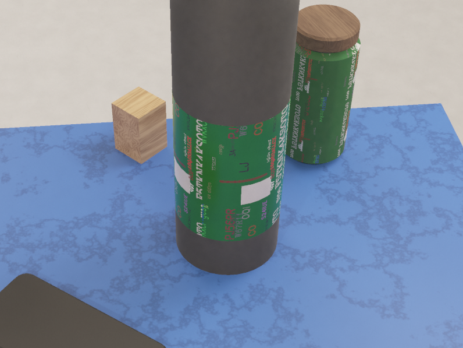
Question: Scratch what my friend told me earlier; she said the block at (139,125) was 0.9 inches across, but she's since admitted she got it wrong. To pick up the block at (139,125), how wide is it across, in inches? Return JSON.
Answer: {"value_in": 2}

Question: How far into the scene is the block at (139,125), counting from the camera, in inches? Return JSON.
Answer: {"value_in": 30.3}

